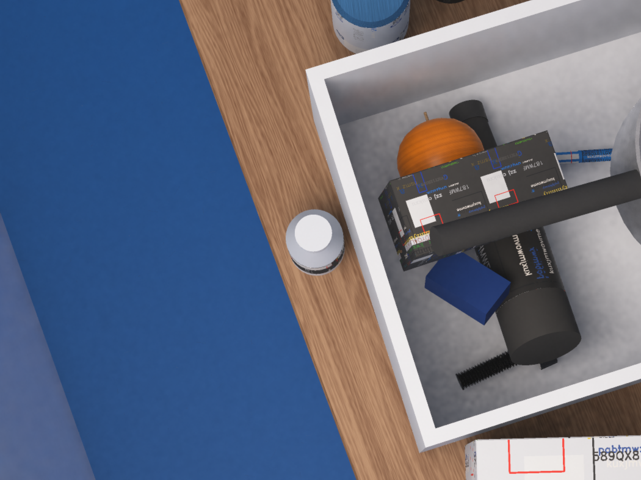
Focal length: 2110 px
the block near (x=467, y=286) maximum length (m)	0.06
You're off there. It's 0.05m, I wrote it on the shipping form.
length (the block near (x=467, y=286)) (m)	0.05
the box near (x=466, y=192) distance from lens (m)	1.32
